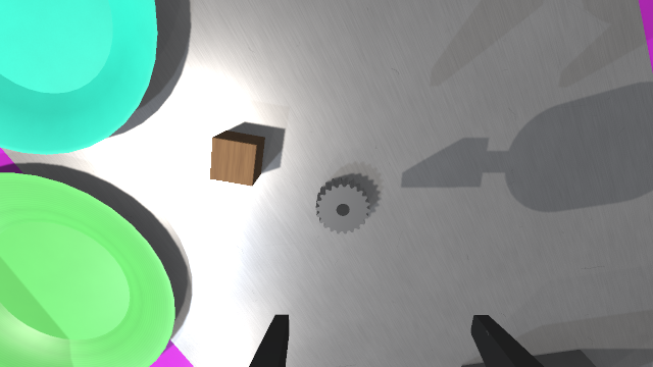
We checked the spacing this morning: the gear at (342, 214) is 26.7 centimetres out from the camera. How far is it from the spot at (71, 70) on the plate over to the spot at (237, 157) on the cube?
14.8 centimetres

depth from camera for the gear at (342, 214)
26.7 centimetres

